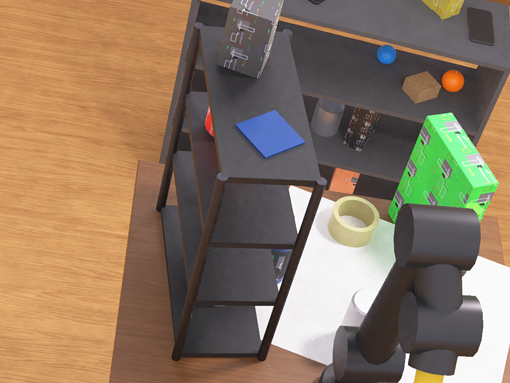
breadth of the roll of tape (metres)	0.09
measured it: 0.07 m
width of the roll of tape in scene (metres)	0.07
